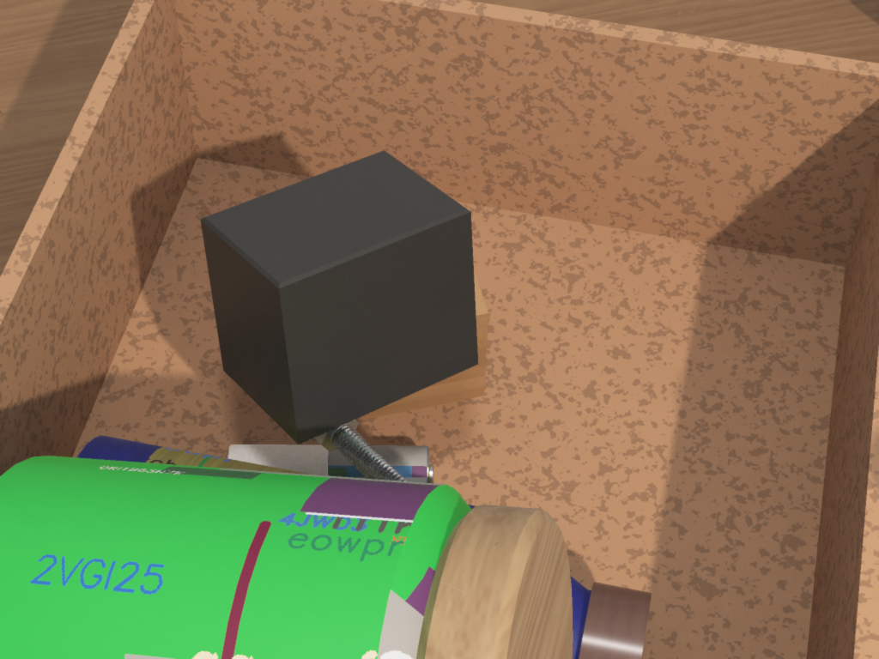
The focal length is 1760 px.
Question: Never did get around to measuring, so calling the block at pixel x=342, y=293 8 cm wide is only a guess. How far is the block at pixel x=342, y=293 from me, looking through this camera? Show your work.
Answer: True span: about 6.2 cm
Opposite edges: (218, 343), (472, 248)
Span in pixels = sqrt((472 - 218)^2 + (343 - 248)^2) = 271 px
Depth = focal length * true span / span in pixels = 1760 * 6.2 / 271 = 40.3 cm
